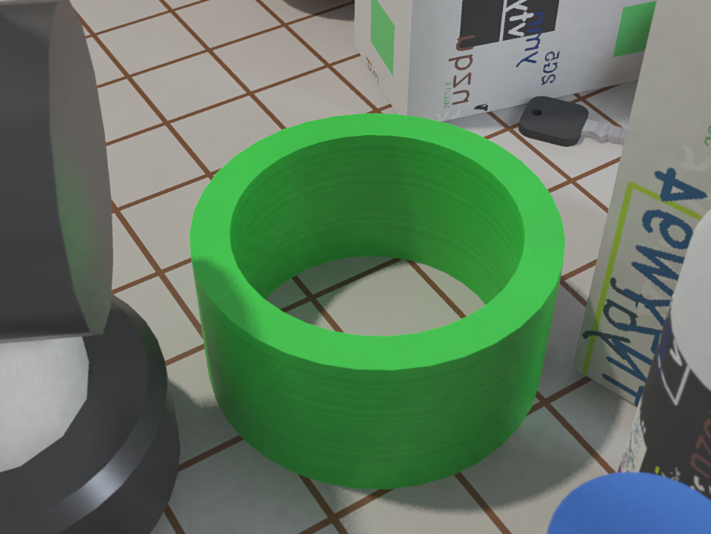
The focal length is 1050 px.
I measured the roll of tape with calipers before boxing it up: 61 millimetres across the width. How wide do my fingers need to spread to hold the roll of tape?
61 millimetres.

